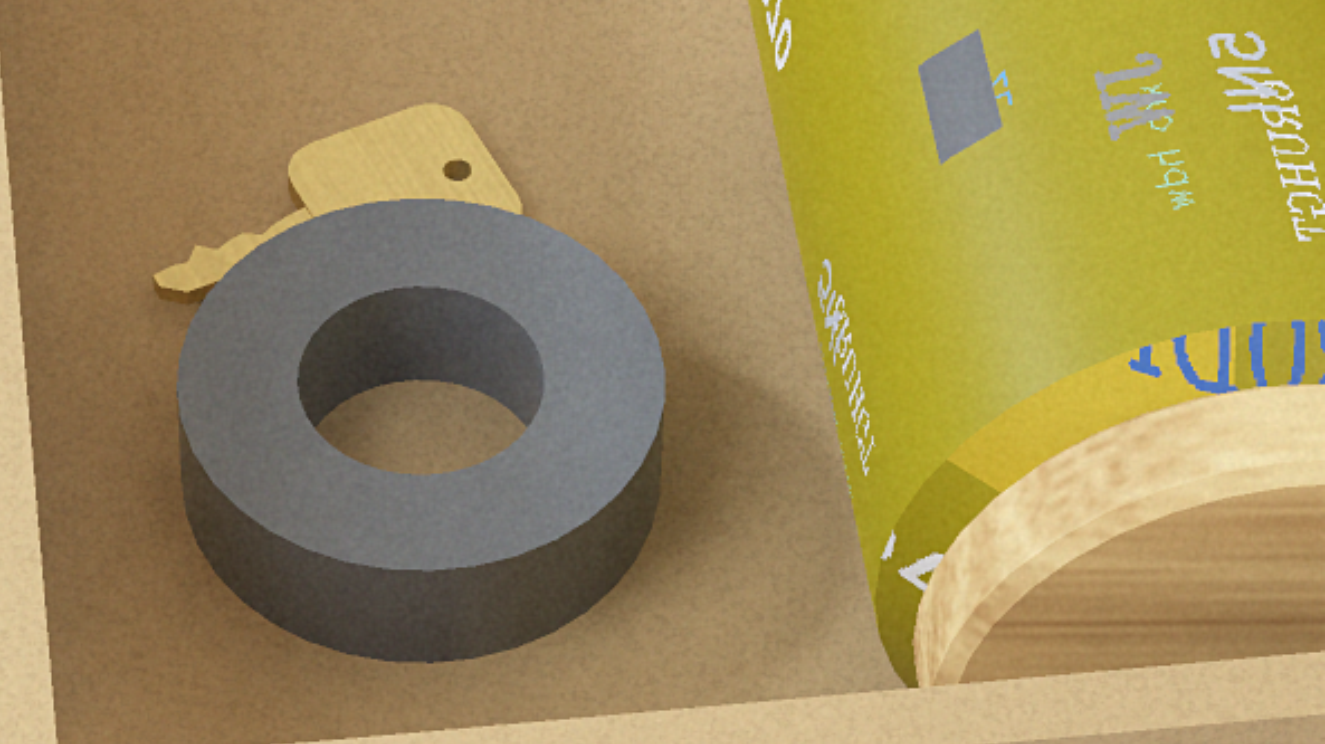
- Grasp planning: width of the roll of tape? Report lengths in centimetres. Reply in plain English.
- 6.2 centimeters, roughly.
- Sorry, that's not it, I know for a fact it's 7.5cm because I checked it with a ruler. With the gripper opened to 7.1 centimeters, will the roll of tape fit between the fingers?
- no
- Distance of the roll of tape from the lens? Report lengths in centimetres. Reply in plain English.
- The depth is 88.6 centimeters.
